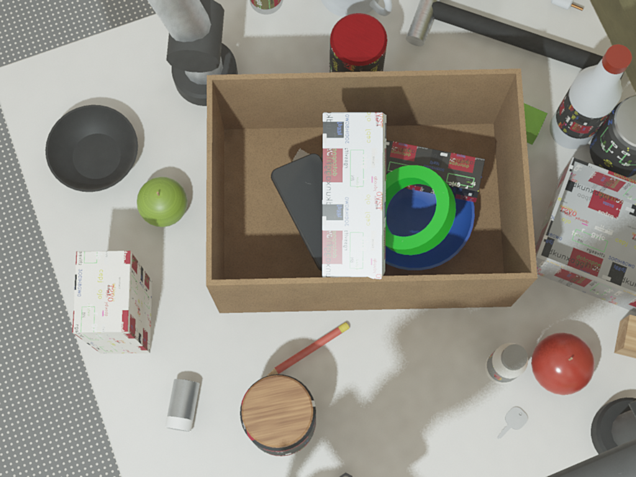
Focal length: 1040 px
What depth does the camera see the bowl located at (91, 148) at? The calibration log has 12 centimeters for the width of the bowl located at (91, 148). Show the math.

Physical span = 12.0 cm (from the question)
Edges: (45, 148), (137, 148)
Apparent span = 137 − 45 = 92 px
Depth = focal length × physical span / apparent span = 1040 × 12.0 / 92 = 135.7 cm
